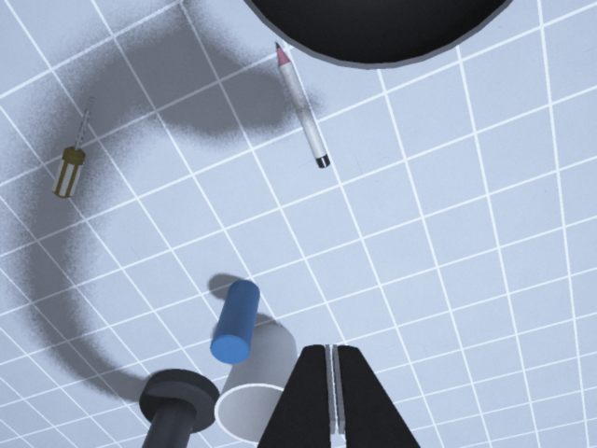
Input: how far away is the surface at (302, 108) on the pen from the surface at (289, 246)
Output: Approximately 5 in
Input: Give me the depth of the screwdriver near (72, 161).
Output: Approximately 11.2 in
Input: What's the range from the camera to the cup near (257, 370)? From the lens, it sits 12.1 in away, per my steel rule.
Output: 12.1 in
